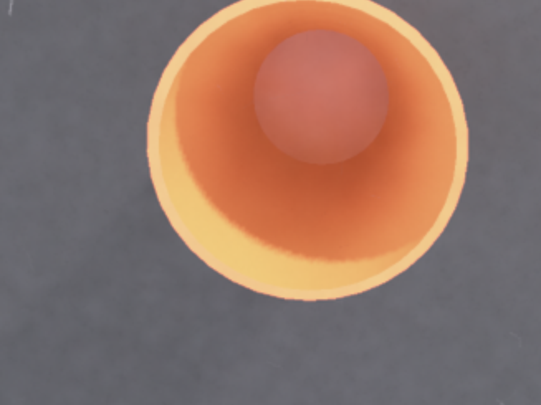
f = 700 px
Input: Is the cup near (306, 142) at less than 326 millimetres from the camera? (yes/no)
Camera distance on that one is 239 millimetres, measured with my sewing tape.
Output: Yes
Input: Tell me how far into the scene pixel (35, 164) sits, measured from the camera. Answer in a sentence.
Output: Along the camera's viewing axis, pixel (35, 164) is 255 millimetres out.
